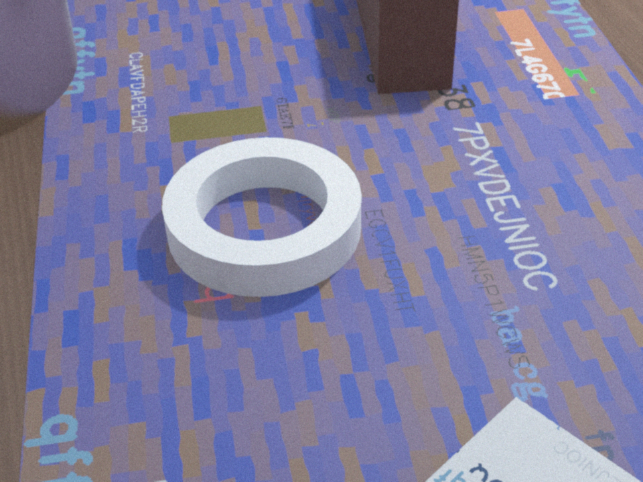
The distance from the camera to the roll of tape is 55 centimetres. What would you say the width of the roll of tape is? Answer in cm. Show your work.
Distance from the camera = 55.0 cm (your figure)
Edge pixels: (163, 217), (360, 217)
Apparent size = 360 - 163 = 197 px
Focal length ≈ 970 px
True size = distance from the camera · apparent size / focal length = 55.0 · 197 / 970 = 11.2 cm
